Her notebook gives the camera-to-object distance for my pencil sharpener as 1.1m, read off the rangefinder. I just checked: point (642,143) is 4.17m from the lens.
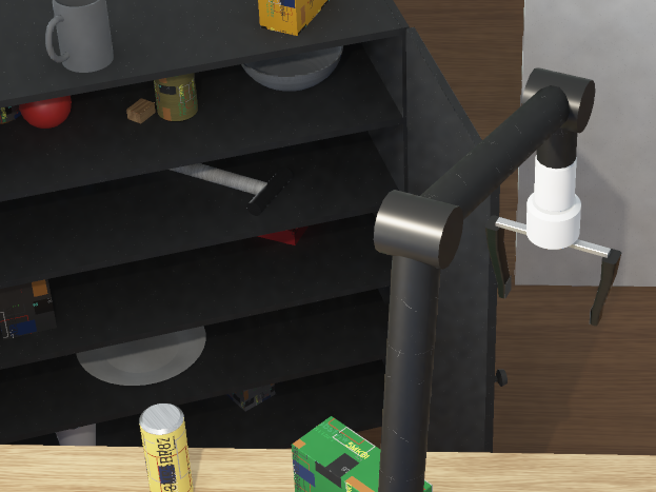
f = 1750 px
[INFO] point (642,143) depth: 4.17m.
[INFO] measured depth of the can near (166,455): 2.64m.
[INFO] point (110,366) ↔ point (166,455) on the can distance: 1.33m.
